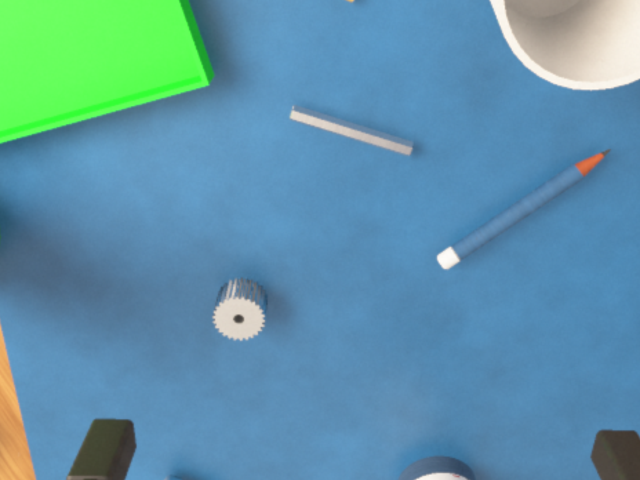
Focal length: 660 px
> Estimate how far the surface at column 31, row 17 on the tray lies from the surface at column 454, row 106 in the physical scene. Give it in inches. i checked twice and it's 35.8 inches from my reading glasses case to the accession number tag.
Approximately 8.6 inches.
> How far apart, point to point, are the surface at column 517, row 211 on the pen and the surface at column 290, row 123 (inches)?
Approximately 5.3 inches.
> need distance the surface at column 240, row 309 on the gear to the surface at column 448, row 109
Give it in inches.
Approximately 6.3 inches.
